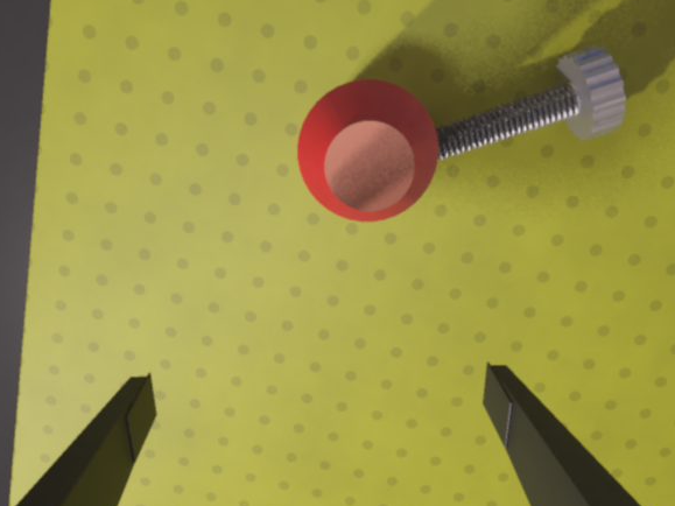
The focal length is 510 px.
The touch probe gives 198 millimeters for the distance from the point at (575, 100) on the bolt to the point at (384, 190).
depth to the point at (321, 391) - 439 millimeters
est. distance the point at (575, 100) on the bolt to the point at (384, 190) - 198 millimeters
